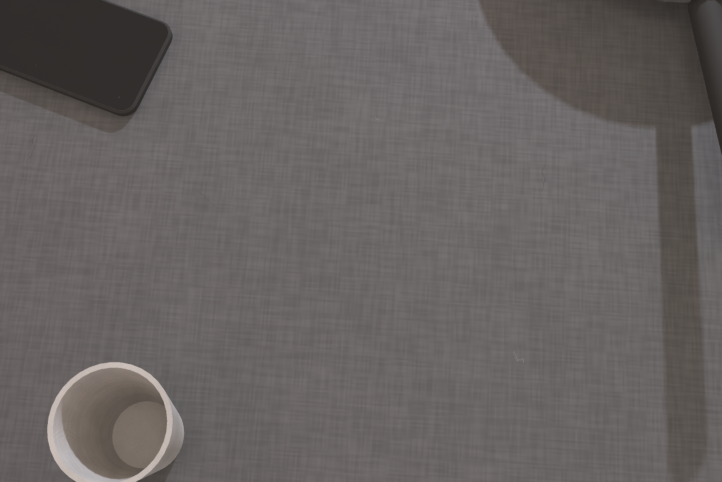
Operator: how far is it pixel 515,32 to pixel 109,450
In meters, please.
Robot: 0.399 metres
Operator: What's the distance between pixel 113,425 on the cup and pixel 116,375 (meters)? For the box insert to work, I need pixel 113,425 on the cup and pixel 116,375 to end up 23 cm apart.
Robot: 0.074 metres
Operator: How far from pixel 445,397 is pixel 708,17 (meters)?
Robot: 0.308 metres
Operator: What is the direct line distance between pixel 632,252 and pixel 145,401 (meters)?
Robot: 0.336 metres
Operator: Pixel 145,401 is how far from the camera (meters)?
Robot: 0.583 metres
